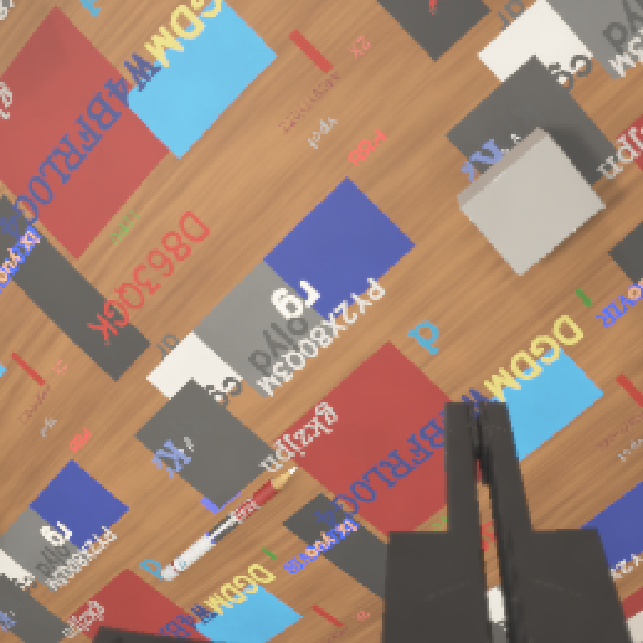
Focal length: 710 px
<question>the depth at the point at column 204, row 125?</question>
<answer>Estimated at 27.5 cm.</answer>
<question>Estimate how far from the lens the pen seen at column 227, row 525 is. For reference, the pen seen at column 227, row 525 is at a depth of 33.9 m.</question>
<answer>Roughly 33.9 cm. The 33.9 m figure must have the wrong number or unit.</answer>
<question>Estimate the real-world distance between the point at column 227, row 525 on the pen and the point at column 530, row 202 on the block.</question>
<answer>Around 21 cm, point to point.</answer>
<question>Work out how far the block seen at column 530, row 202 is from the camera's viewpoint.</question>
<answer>Roughly 24.7 cm from the viewpoint.</answer>
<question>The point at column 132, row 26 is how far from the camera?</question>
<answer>Its depth is about 26.3 cm.</answer>
